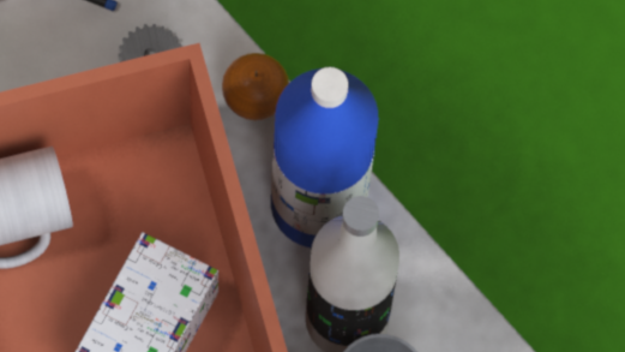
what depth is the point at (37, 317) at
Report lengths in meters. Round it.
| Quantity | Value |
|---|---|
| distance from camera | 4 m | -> 4
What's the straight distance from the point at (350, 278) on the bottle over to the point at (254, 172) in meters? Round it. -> 0.3
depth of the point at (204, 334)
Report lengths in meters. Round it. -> 4
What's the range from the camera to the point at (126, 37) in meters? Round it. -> 4.1
